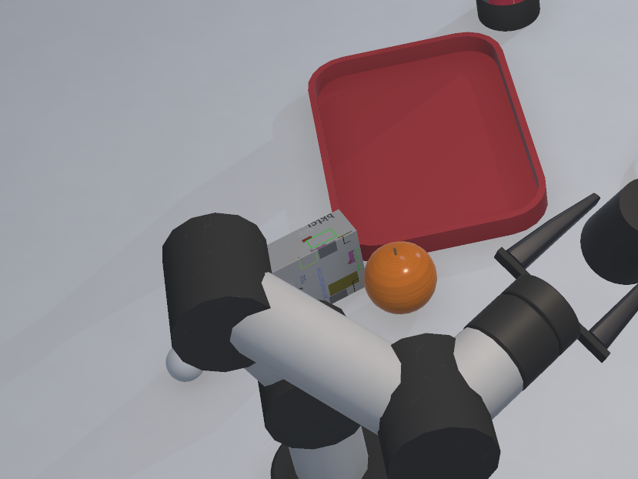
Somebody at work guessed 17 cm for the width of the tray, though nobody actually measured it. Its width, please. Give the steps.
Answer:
Depth ≈ 193.6 cm
Edges: (323, 167), (527, 124)
Size in the image = √((527 - 323)² + (167 - 124)²) = 208 px
Focal length ≈ 1750 px
True size = depth × size in the image / focal length = 193.6 × 208 / 1750 = 23.0 cm
